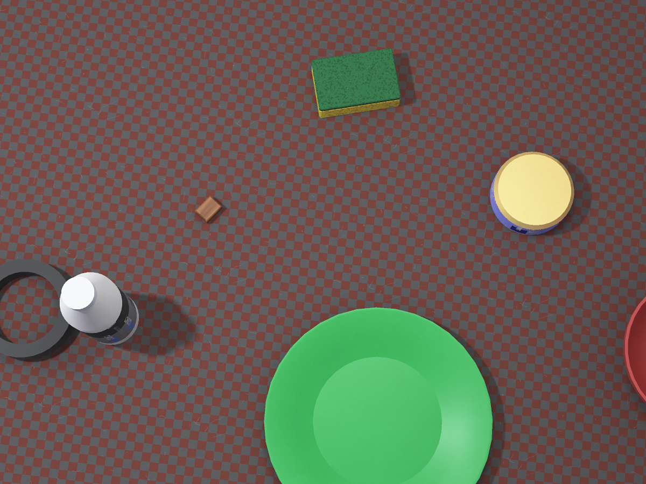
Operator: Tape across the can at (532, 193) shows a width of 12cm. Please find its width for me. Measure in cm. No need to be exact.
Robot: 12cm
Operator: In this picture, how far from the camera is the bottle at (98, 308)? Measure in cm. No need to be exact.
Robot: 141cm
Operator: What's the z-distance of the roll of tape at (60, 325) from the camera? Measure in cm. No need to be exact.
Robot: 157cm
